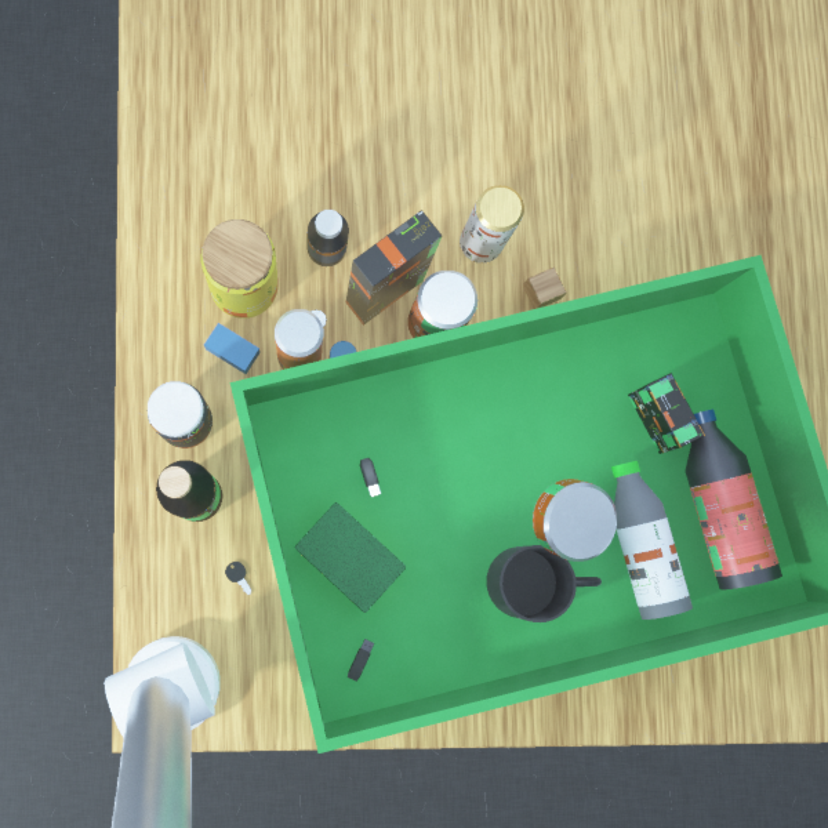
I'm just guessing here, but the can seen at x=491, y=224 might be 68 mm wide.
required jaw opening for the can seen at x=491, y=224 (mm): 50
